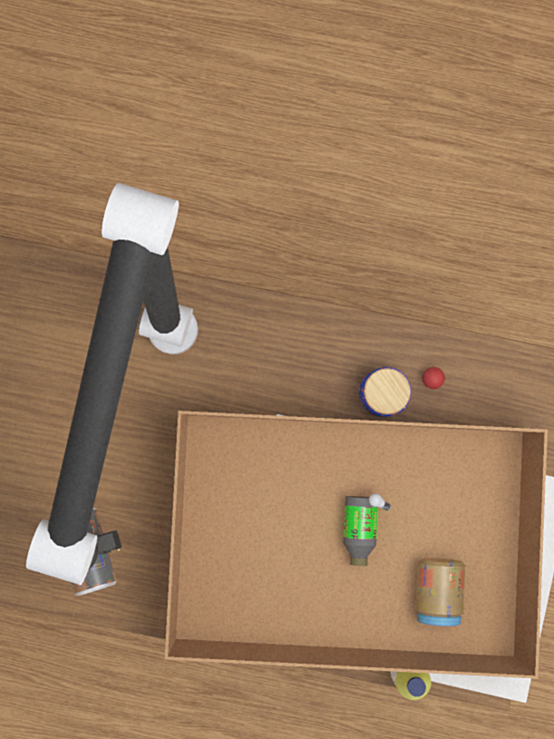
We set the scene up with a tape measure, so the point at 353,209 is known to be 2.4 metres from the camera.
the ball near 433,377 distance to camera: 1.7 metres
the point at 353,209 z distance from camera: 2.4 metres
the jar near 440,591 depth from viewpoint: 1.6 metres
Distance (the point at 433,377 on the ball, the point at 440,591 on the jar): 0.3 metres
